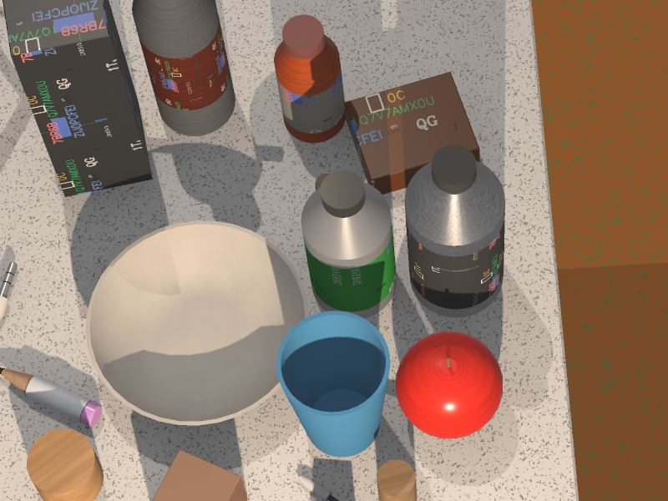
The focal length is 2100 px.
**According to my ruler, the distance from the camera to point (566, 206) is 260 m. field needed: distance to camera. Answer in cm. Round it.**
Roughly 262 centimeters. The 260 m figure must have the wrong number or unit.

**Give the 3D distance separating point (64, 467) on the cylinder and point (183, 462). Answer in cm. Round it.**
Around 9 centimeters.

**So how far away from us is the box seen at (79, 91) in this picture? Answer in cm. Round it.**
Around 147 centimeters.

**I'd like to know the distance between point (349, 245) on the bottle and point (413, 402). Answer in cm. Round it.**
Around 12 centimeters.

